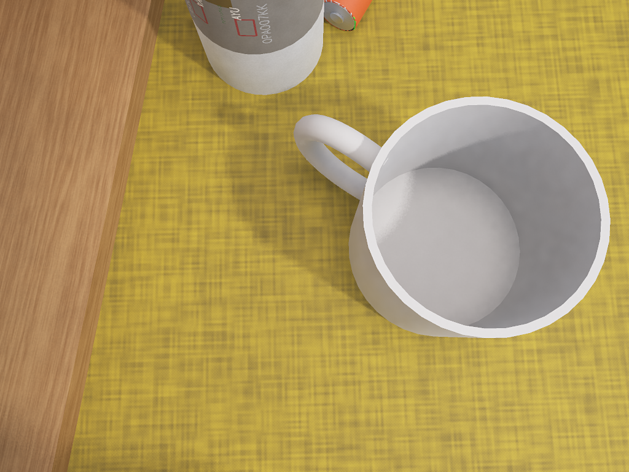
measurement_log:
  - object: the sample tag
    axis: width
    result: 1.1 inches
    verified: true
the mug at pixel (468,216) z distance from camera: 10 inches
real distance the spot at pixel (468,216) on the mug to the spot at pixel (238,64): 5 inches
